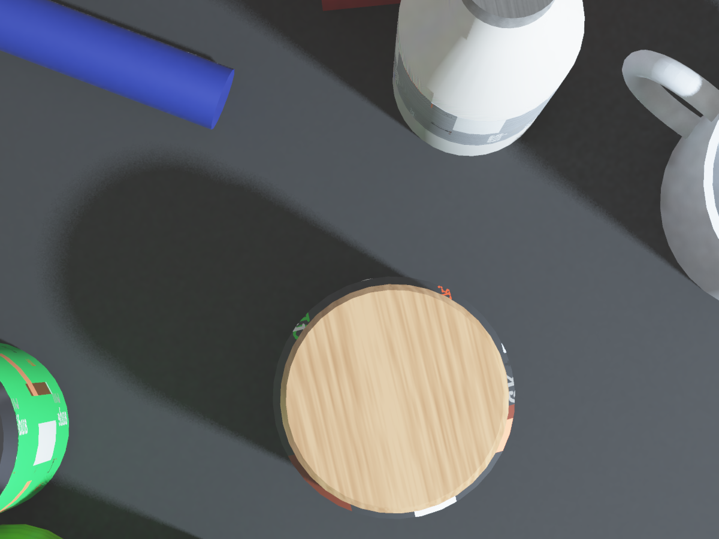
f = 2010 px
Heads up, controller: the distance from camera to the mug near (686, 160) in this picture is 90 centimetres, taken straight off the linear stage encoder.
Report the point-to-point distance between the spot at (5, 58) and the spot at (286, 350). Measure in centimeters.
22.9 centimetres

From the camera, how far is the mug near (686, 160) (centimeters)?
90 centimetres

